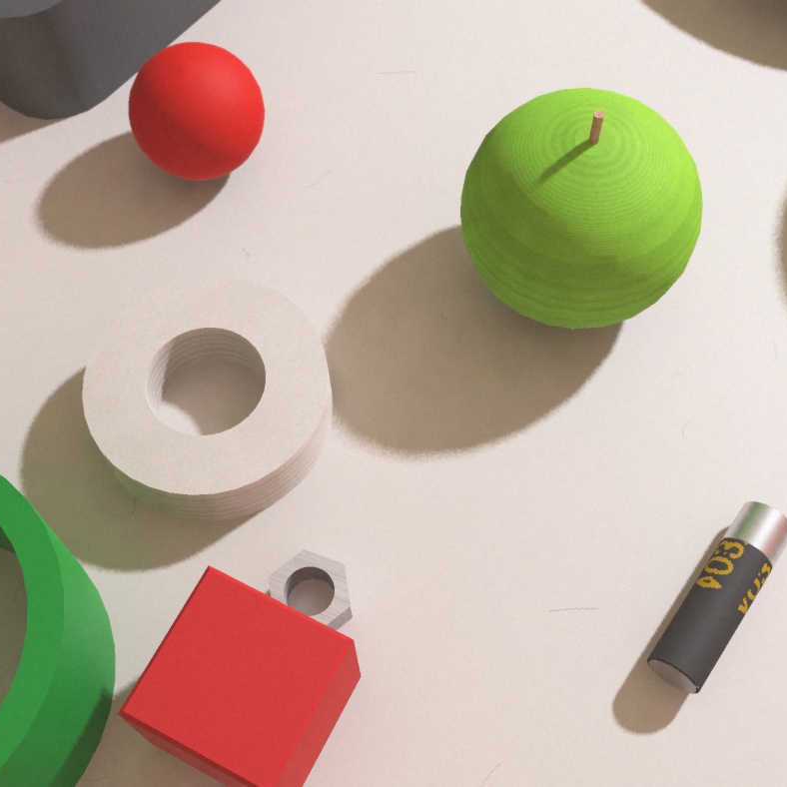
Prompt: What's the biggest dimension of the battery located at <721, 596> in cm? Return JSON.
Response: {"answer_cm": 5}

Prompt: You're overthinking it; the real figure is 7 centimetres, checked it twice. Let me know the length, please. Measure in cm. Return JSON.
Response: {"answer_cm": 7}

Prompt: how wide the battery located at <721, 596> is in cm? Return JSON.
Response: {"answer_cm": 2}

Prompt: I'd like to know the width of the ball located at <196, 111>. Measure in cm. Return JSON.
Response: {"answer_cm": 5}

